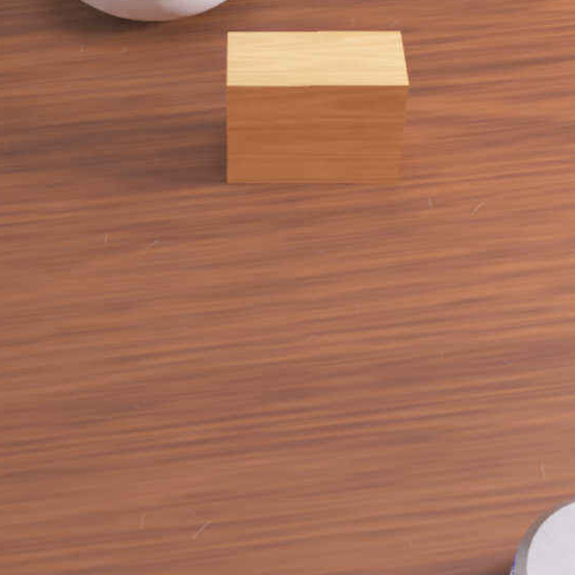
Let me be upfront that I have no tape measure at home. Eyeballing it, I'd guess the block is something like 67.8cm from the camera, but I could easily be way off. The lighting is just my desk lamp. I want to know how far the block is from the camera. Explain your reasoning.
True size ~ 9.2 cm
Opposite edges: (227, 107), (404, 107)
Size in the image = 404 - 227 = 177 px
Focal length ~ 1240 px
Depth = focal length * true size / size in the image = 1240 * 9.2 / 177 = 64.5 cm
